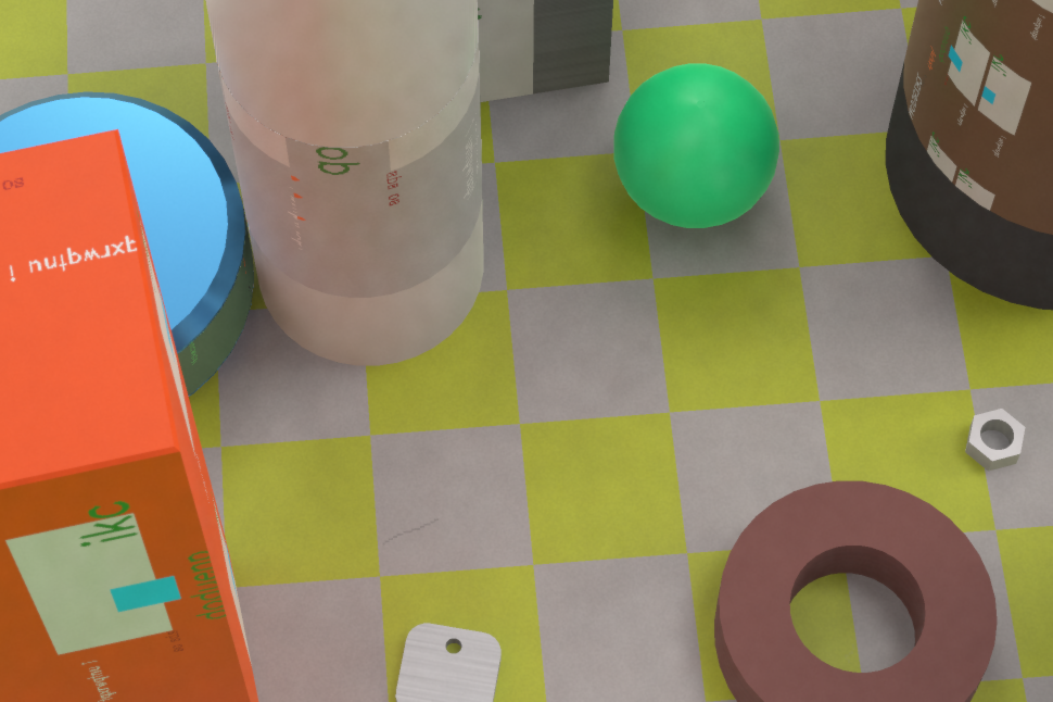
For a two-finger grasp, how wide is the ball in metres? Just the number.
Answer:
0.042
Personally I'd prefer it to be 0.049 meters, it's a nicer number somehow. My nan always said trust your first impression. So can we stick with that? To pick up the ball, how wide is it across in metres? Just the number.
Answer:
0.042
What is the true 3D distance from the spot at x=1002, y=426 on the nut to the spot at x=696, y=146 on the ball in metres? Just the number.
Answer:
0.104
